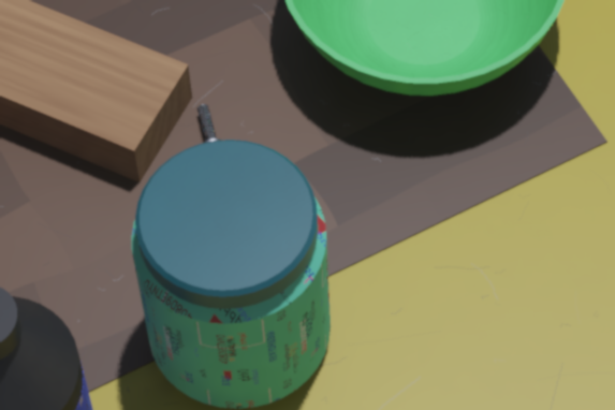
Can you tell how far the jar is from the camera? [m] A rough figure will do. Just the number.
0.99
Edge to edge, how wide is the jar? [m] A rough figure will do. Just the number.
0.08
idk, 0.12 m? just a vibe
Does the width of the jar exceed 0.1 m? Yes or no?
no
